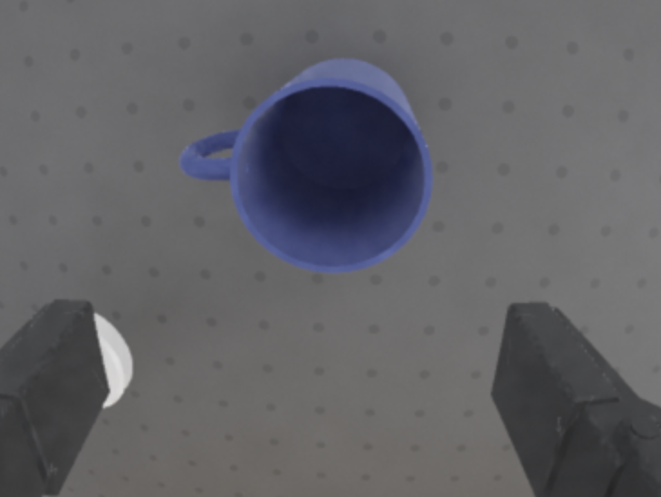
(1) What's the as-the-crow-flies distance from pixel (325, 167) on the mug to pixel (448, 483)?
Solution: It comes to 293 mm.
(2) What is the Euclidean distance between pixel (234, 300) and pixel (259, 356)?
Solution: roughly 49 mm
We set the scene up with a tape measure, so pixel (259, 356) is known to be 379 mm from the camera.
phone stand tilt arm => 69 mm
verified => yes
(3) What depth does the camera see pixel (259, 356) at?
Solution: It's 379 mm away.
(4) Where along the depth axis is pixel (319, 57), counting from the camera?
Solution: 290 mm from the camera.
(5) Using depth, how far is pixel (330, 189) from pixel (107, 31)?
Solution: I get 171 mm.
